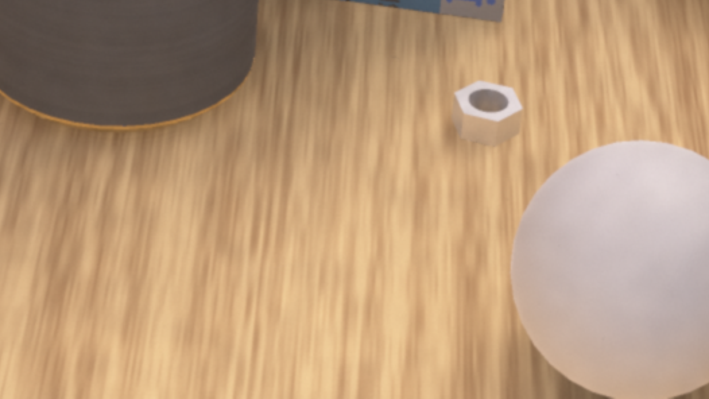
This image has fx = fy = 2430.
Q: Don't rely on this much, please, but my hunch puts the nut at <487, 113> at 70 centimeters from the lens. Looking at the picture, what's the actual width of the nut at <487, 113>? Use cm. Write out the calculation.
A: Depth ≈ 63.5 cm
Edge pixels: (453, 106), (519, 120)
Span in pixels = sqrt((519 - 453)^2 + (120 - 106)^2) = 67 px
Real span = depth * span in pixels / focal length = 63.5 * 67 / 2430 = 1.8 cm
